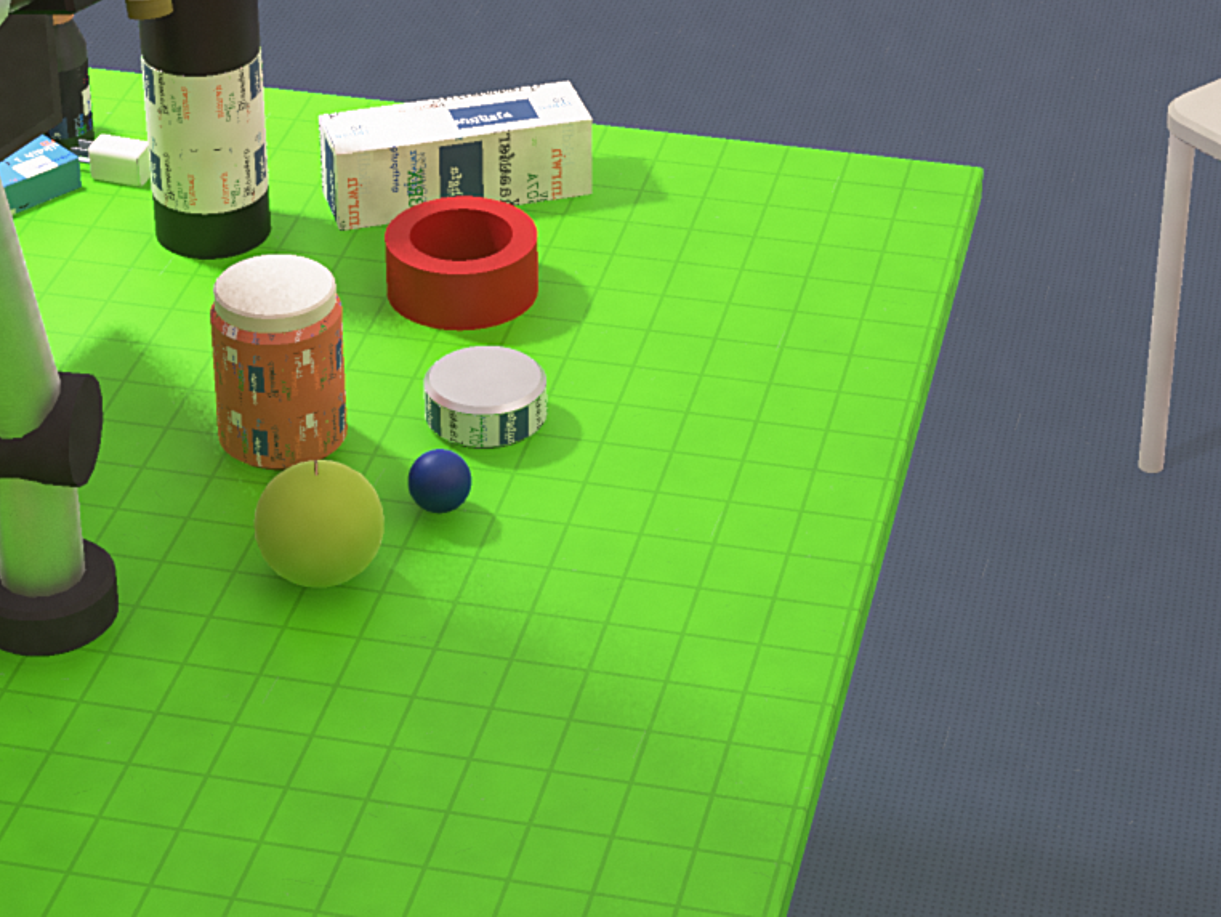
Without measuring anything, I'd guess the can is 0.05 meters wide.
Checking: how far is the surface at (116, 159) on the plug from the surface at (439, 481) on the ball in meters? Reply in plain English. Around 0.53 meters.
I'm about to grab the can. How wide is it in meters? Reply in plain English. Just about 0.08 meters.
